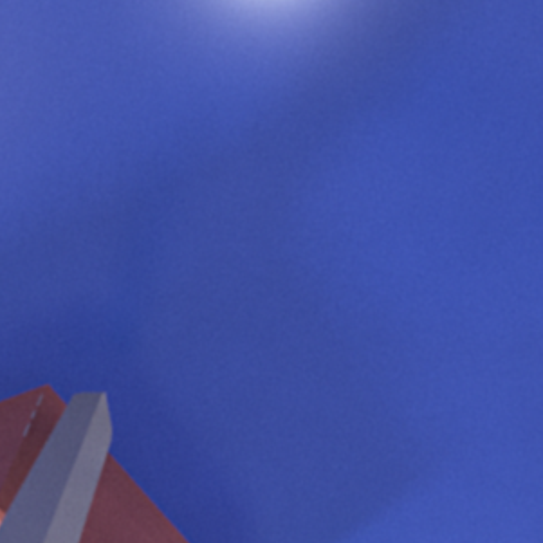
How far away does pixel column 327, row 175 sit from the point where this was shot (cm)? 11.1
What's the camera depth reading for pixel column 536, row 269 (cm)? 12
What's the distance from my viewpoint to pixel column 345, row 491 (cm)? 15.6
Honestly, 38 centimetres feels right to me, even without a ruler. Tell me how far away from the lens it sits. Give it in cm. 15.6
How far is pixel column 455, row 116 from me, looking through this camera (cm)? 10.4
